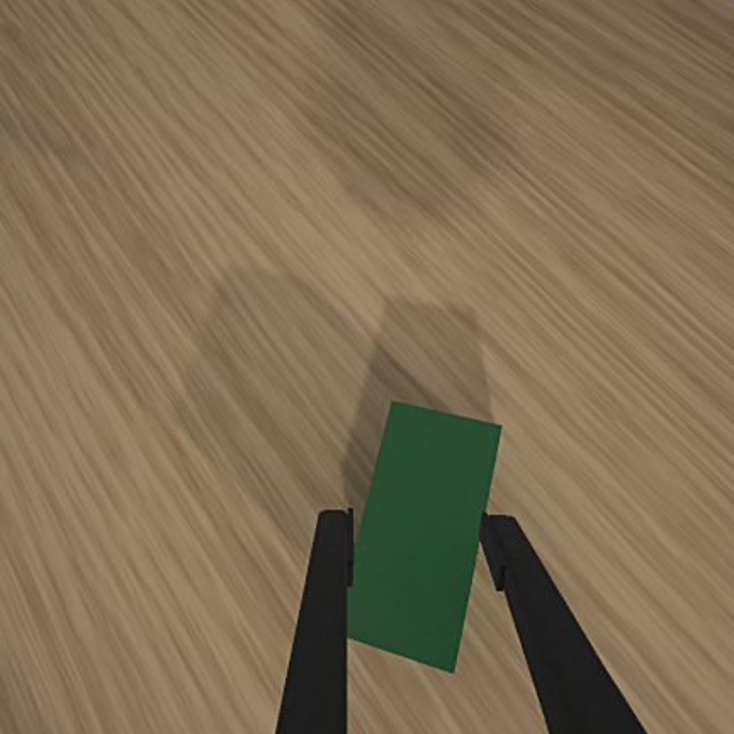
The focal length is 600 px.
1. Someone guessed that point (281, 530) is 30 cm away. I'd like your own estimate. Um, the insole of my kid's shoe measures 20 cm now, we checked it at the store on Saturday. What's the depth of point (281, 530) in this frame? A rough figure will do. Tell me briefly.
In camera coordinates, point (281, 530) has a depth of 29 cm.
